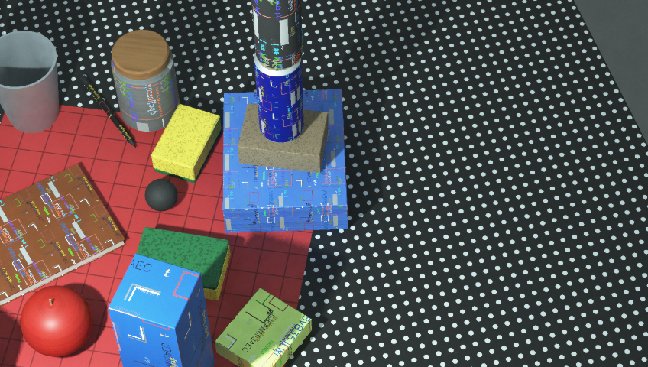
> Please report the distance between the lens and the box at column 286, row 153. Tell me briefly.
The range from the camera to the box at column 286, row 153 is 5.9 feet.
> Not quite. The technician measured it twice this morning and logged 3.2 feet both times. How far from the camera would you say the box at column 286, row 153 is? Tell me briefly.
The camera sees the box at column 286, row 153 at a depth of 3.2 feet.
